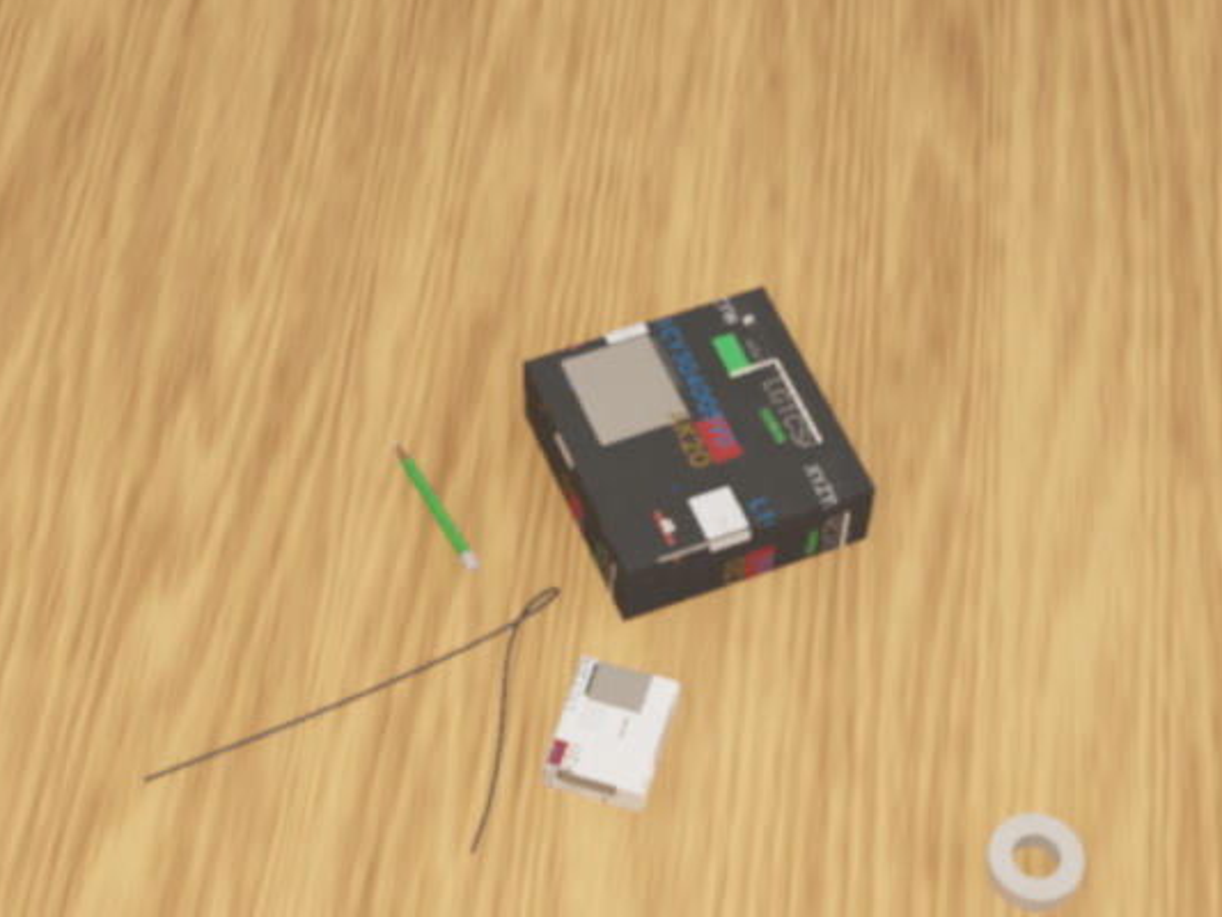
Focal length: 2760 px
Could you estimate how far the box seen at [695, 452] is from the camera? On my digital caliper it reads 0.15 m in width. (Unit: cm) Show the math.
True span ≈ 15.0 cm, as given
Opposite edges: (561, 495), (828, 404)
Apparent span = sqrt((828 - 561)^2 + (495 - 404)^2) = 282 px
Depth = focal length * true span / apparent span = 2760 * 15.0 / 282 = 146.8 cm
